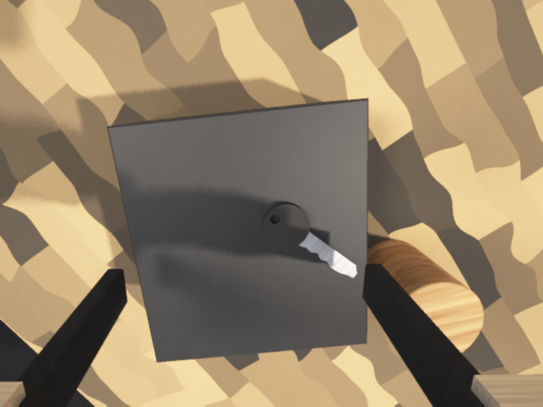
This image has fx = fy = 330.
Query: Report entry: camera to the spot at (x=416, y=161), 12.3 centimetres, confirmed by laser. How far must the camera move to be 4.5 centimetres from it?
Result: It works out to 7.8 centimetres.
